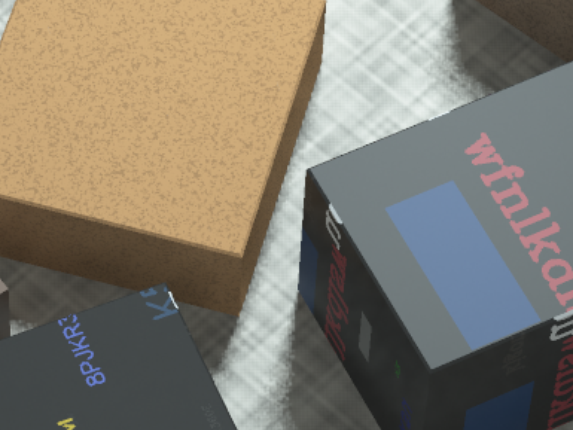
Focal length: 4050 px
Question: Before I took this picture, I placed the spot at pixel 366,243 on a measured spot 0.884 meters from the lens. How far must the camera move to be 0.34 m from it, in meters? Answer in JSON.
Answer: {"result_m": 0.544}

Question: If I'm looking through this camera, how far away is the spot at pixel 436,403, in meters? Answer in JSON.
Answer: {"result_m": 0.881}

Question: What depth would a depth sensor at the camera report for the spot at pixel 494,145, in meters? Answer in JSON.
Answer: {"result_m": 0.899}

